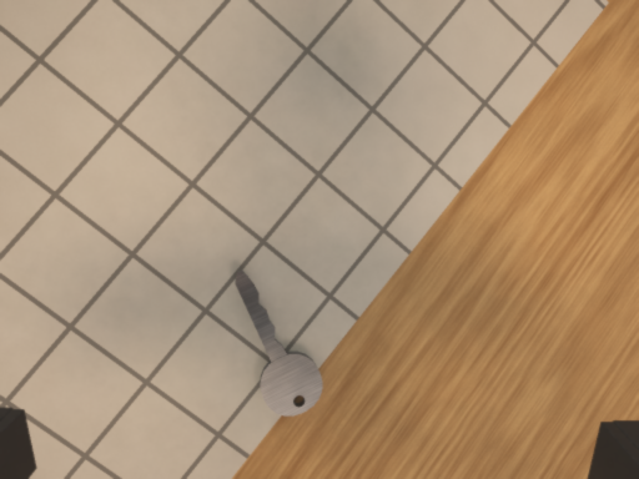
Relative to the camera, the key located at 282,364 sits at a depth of 149 millimeters.
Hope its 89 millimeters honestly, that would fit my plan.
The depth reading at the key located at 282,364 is 149 millimeters.
